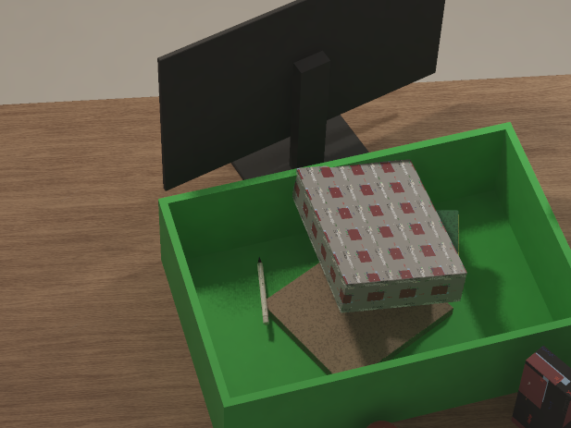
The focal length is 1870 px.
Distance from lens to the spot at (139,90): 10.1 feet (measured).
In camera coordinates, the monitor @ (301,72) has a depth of 7.3 feet.
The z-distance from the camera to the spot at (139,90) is 10.1 feet.
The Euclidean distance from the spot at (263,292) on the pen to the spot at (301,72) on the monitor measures 0.9 feet.
